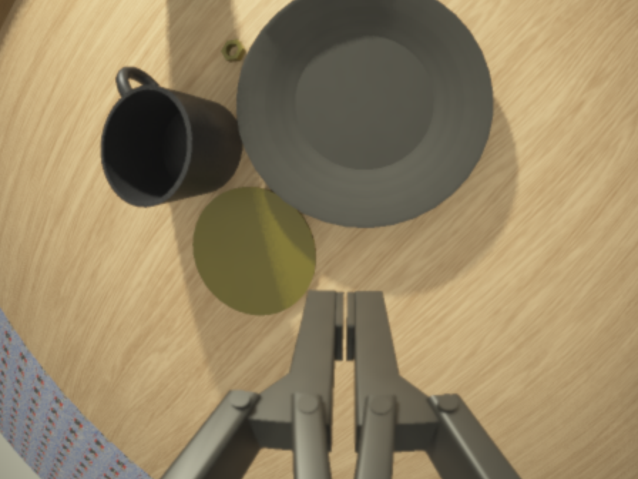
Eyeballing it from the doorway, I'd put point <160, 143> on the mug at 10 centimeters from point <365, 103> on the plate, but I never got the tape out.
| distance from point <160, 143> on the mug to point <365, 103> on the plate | 16.7 centimeters |
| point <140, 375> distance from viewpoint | 33.8 centimeters |
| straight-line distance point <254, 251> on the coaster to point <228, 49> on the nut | 16 centimeters |
